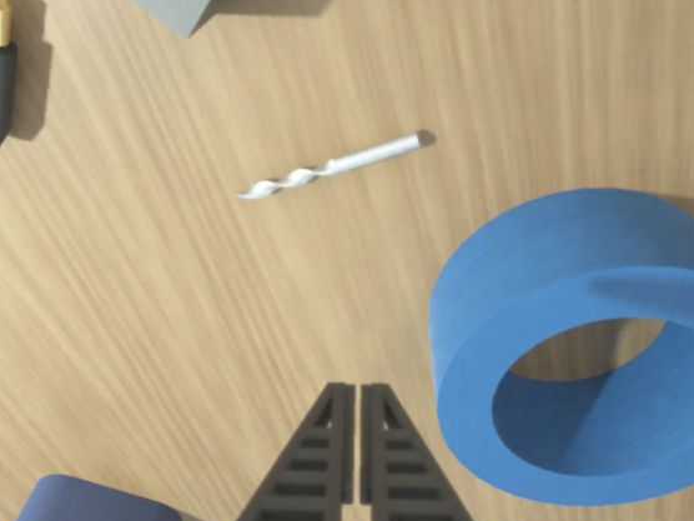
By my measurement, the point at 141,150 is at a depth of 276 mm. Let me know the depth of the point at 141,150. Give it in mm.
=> 276 mm
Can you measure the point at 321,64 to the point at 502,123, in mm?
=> 83 mm
